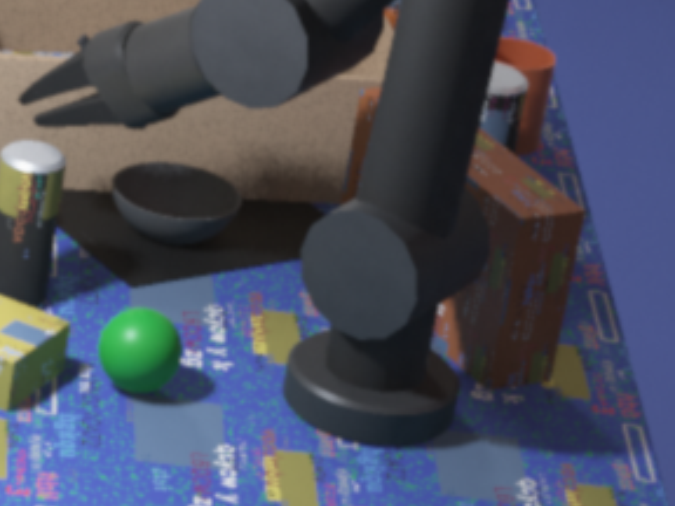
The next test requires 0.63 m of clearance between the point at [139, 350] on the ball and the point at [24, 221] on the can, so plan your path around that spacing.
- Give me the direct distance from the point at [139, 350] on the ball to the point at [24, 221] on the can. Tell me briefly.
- Around 0.17 m.
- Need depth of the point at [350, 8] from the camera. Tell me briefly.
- Around 3.13 m.
